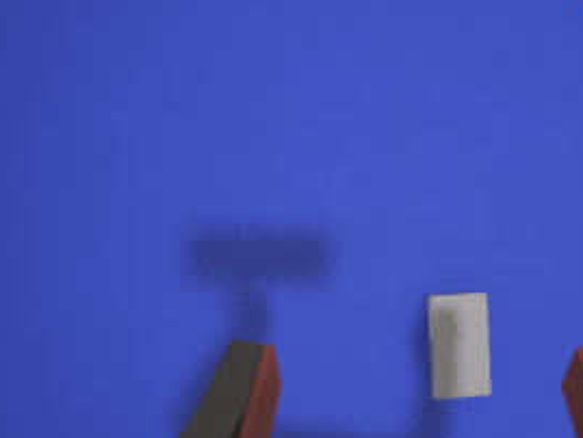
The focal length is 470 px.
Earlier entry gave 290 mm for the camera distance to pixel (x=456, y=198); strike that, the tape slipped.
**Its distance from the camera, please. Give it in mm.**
225

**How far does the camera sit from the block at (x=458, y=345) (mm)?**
200

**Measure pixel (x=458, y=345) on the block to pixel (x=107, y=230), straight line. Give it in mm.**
195

